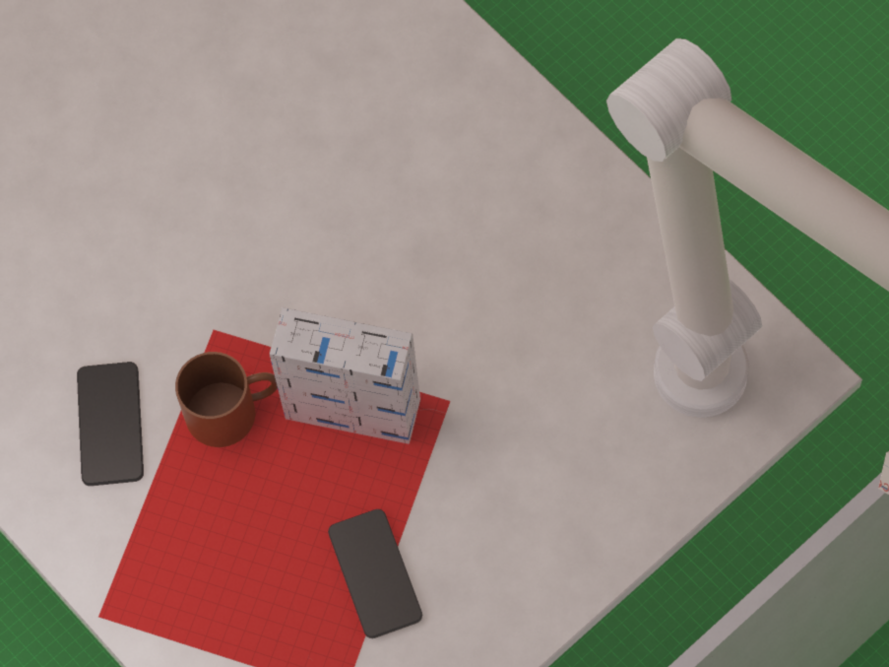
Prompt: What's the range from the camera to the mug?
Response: The depth is 330 centimetres.

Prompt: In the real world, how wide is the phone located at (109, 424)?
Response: I'd estimate 8 centimetres.

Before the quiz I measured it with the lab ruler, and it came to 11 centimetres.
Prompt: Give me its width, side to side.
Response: According to the information above, 11 centimetres.

